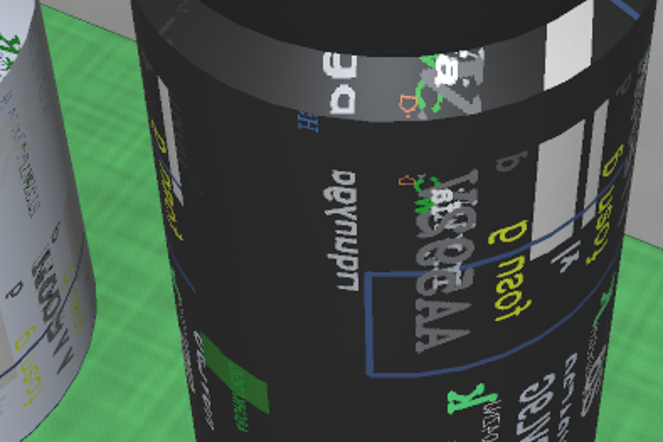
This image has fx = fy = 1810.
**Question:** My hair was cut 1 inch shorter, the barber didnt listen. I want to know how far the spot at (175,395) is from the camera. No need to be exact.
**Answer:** 13 inches

